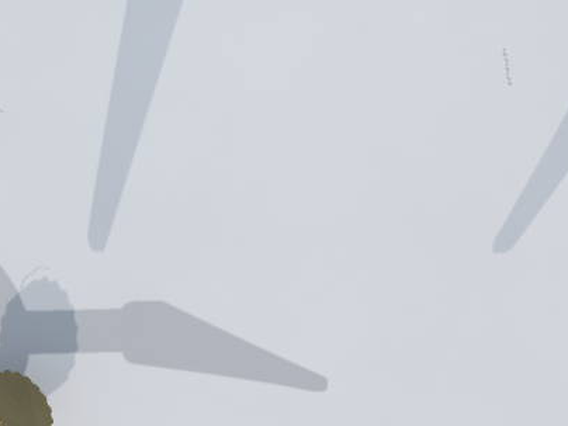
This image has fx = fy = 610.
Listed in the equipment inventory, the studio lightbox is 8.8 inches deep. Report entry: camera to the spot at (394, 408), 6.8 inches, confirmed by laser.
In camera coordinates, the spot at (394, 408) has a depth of 6.8 inches.
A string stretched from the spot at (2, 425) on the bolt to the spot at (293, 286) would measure 3.1 inches.
